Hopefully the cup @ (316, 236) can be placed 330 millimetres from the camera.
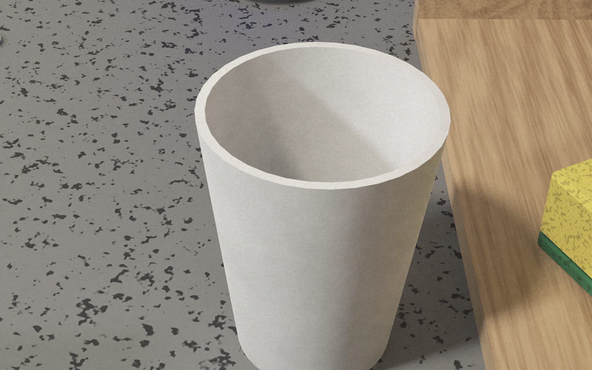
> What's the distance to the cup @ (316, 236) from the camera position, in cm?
30.8cm
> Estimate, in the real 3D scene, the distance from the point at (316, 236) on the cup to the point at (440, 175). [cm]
15.5cm
